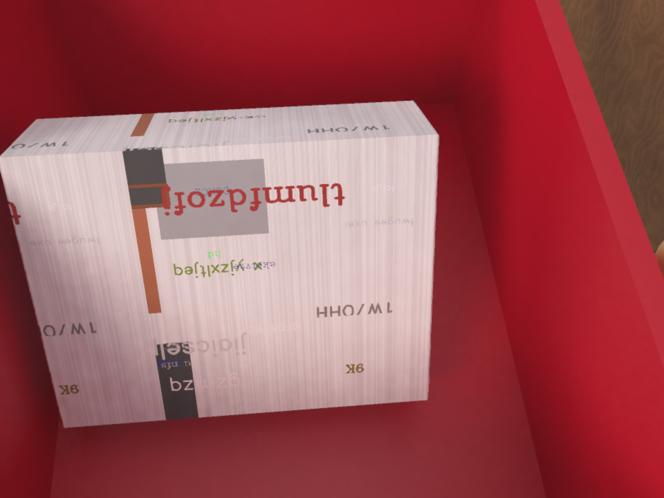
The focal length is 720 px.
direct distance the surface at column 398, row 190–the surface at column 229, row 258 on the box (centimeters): 8.8
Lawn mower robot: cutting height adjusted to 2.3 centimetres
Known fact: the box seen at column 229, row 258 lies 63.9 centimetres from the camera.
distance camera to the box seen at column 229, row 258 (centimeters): 63.9
